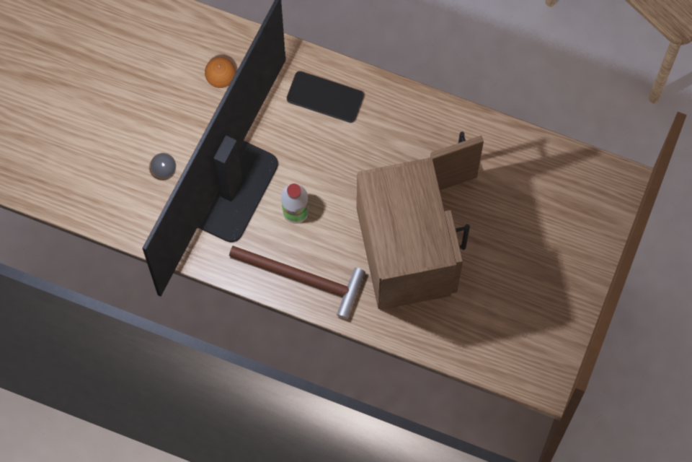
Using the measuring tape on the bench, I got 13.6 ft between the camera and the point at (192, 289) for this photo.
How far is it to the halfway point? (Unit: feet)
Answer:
6.8
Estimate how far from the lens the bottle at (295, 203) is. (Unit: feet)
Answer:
11.2
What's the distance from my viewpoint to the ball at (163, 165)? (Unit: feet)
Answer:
11.4
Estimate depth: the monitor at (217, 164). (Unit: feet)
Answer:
11
